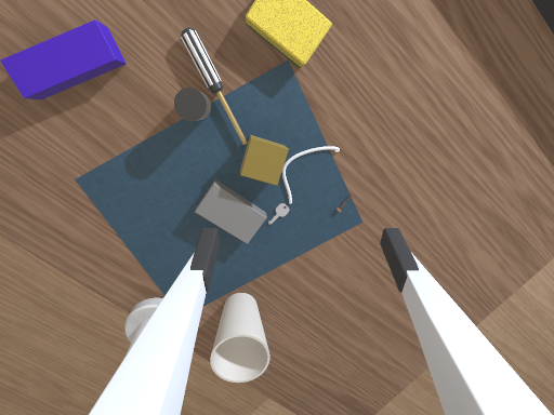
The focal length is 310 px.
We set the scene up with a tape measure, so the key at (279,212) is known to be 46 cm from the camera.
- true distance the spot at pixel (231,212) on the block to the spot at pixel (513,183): 45.1 cm
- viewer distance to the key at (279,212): 46 cm
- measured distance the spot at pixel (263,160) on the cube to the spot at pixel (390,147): 19.7 cm
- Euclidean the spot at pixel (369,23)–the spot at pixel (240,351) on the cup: 48.8 cm
